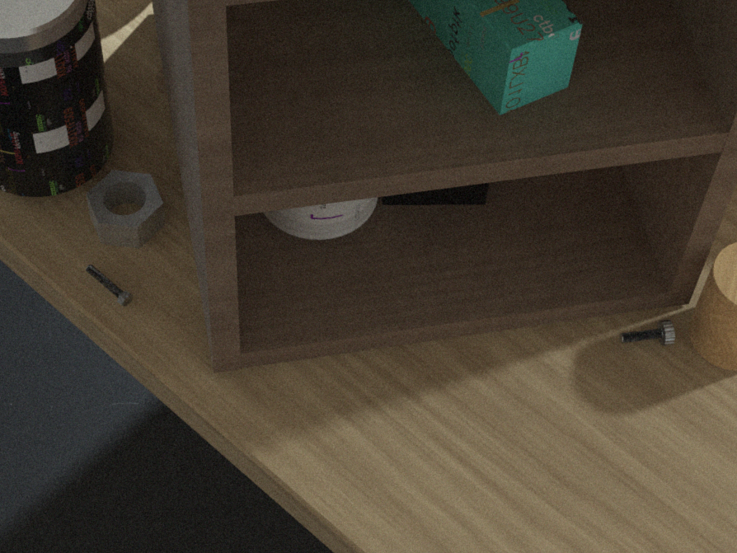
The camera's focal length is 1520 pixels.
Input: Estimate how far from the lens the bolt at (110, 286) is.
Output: 84.1 centimetres
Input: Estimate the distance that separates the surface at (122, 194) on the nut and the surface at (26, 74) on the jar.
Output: 10.8 centimetres
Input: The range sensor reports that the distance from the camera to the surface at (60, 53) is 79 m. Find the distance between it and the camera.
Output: 79 m can't be right. It looks like about 79 centimetres.
